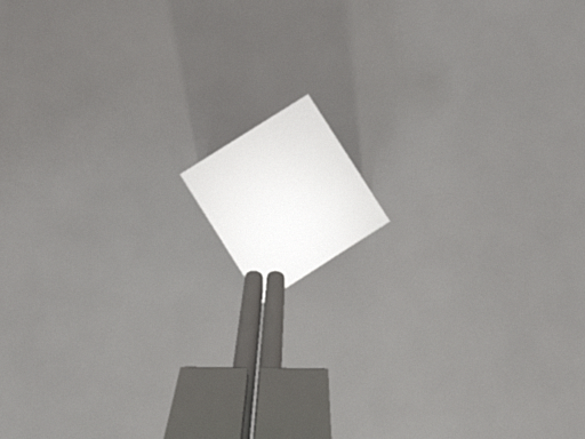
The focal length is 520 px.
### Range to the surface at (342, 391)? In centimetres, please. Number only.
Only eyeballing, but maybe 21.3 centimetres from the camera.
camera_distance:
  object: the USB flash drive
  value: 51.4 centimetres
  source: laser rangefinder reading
23.9

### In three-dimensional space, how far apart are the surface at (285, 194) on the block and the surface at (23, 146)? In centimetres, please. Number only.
13.6

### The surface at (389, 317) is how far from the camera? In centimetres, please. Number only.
24.1

